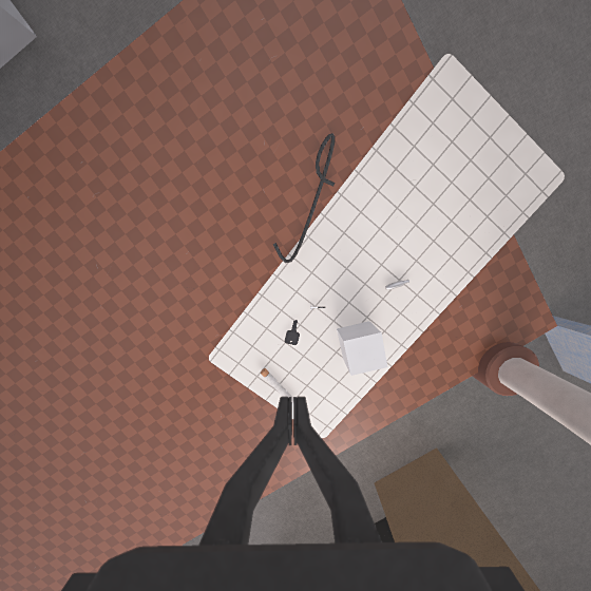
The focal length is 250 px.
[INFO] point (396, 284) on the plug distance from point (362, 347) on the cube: 11.5 centimetres
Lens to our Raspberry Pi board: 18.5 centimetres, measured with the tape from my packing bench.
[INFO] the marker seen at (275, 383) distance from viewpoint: 42.1 centimetres
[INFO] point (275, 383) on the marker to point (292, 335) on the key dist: 8.7 centimetres
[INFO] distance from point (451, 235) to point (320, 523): 179.6 centimetres
